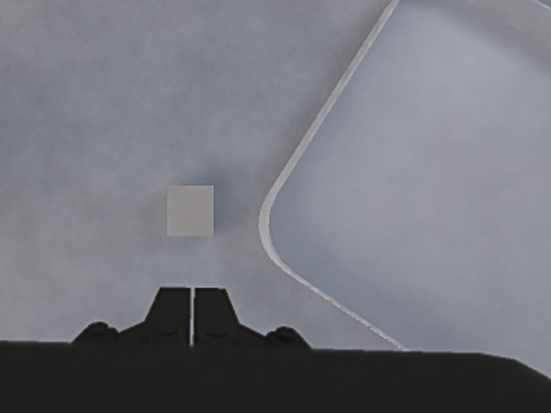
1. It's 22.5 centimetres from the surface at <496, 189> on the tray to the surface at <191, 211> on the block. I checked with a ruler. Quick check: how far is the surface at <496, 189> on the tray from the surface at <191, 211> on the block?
22.5 centimetres.
